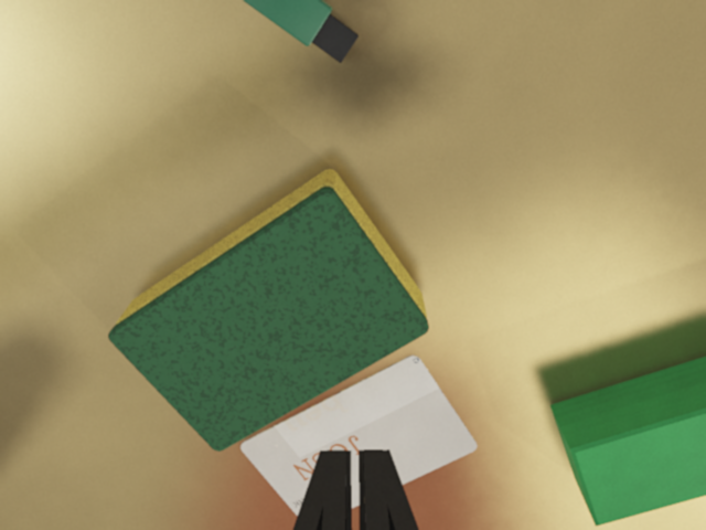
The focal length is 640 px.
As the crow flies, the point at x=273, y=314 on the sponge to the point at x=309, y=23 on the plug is 9.3 centimetres.
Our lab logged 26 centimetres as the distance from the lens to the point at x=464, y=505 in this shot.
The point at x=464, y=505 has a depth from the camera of 26 centimetres.
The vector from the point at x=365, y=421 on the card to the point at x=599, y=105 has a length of 13.7 centimetres.
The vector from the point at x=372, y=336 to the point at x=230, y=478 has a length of 10 centimetres.
